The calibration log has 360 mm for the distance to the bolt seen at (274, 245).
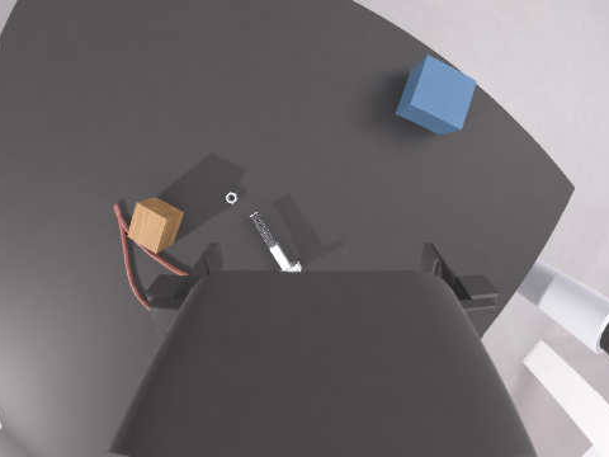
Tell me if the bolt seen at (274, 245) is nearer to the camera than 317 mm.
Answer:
No
